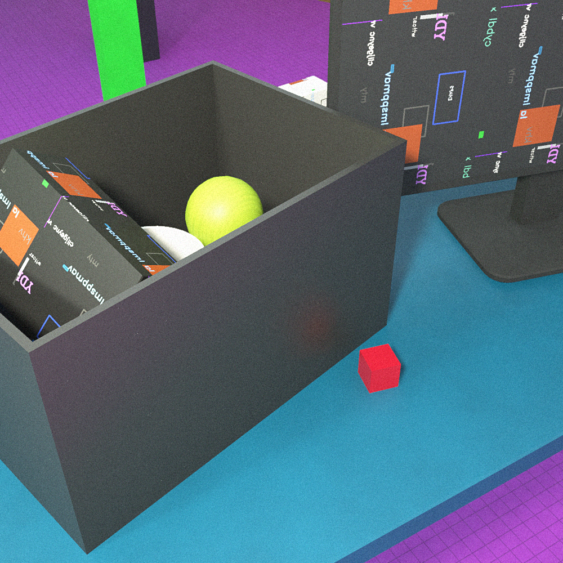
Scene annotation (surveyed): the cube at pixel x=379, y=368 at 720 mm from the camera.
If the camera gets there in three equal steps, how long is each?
240 mm
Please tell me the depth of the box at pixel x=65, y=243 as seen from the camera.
About 559 mm
